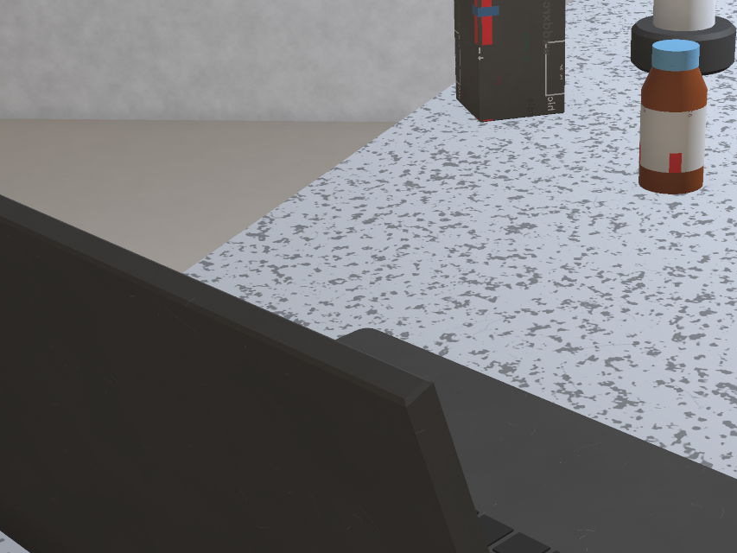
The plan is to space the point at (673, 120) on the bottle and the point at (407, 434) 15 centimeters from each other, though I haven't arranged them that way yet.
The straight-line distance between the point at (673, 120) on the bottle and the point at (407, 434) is 69.1 centimeters.
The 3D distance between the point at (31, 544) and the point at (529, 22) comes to 63.8 centimeters.
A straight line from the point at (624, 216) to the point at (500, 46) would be 22.9 centimeters long.
